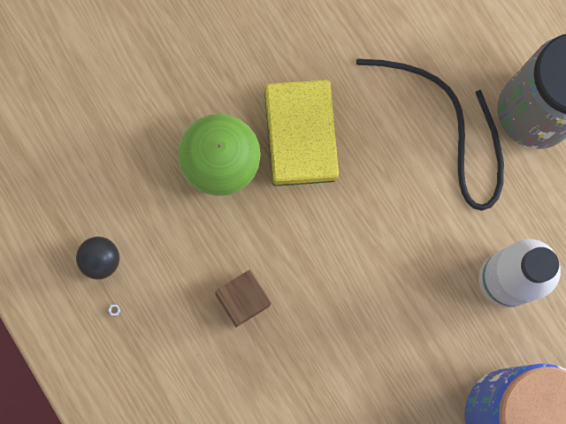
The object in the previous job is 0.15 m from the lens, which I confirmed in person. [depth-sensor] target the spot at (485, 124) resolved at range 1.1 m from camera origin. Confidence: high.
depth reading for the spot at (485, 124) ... 1.1 m
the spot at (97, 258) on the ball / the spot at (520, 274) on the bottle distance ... 0.362 m
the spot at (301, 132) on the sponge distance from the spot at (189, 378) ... 0.243 m
